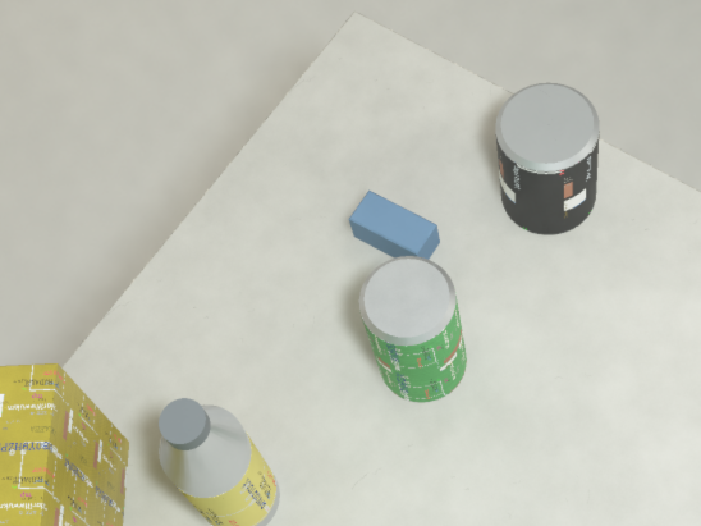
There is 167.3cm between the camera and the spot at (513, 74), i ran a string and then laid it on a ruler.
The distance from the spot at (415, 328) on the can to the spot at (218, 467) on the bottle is 12.7cm.
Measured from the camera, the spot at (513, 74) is 167.3cm away.
